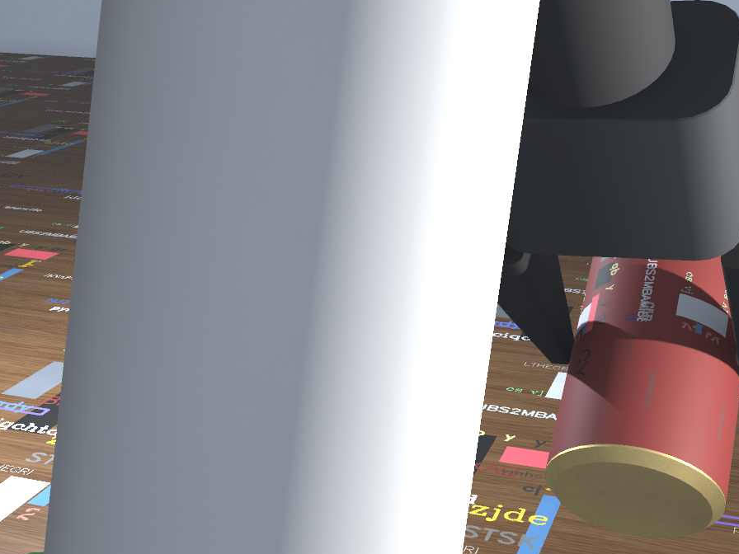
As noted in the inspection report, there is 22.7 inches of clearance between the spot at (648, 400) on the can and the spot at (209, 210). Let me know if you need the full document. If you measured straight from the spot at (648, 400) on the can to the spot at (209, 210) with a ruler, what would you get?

22.7 inches

